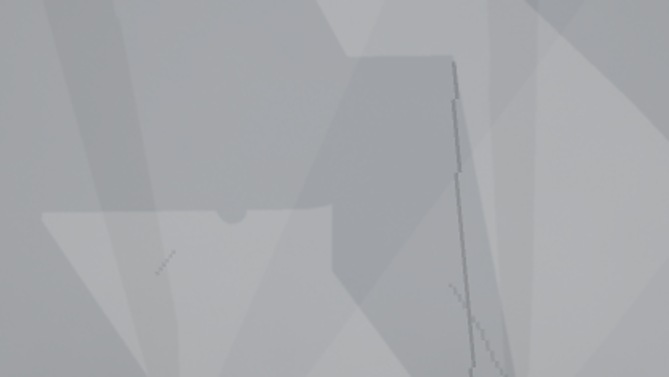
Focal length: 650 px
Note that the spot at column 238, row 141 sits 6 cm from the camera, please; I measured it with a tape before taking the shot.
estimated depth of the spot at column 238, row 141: 6 cm
